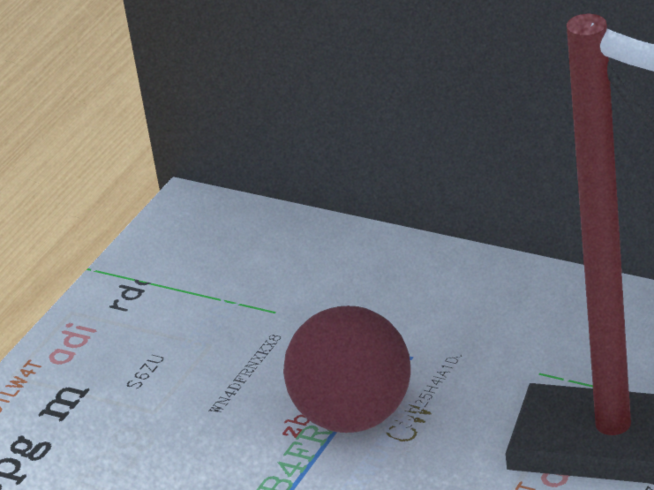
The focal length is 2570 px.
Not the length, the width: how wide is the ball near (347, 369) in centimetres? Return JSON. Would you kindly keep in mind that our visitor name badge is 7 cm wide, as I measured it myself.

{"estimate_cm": 7}

